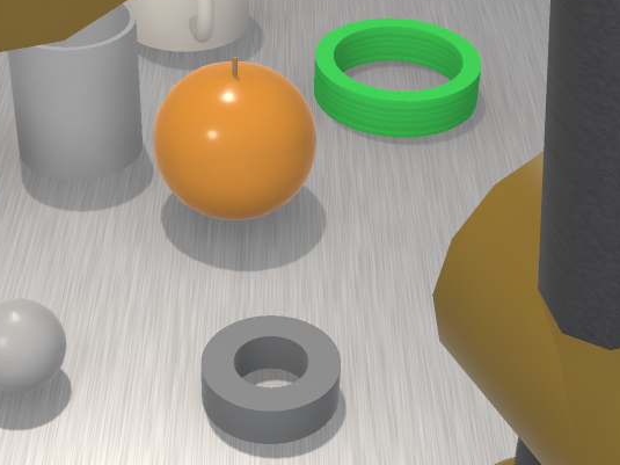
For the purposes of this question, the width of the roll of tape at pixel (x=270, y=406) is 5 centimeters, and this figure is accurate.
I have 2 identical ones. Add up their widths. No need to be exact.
That would be 10 centimeters.
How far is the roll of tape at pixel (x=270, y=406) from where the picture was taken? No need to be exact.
The roll of tape at pixel (x=270, y=406) has a depth from the camera of 47 centimeters.
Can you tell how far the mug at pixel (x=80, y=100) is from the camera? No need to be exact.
The camera sees the mug at pixel (x=80, y=100) at a depth of 59 centimeters.
